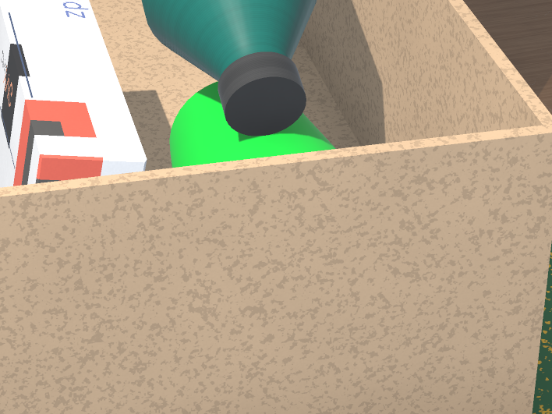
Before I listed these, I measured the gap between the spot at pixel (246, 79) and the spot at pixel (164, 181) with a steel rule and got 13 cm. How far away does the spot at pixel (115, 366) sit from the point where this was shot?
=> 76 cm
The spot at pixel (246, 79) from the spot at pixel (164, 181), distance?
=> 13 cm
